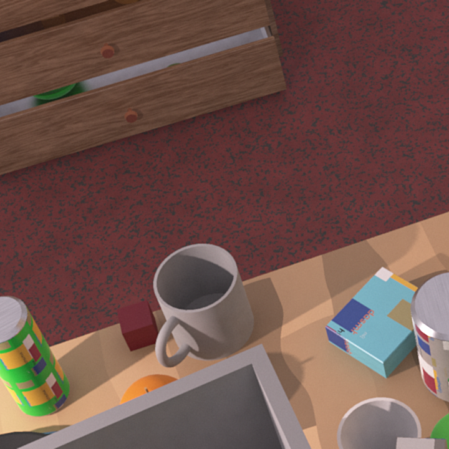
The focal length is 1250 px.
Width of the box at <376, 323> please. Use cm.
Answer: 9.2 centimetres
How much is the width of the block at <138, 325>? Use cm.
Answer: 3.4 centimetres
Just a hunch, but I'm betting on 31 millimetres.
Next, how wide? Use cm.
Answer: 3.4 centimetres
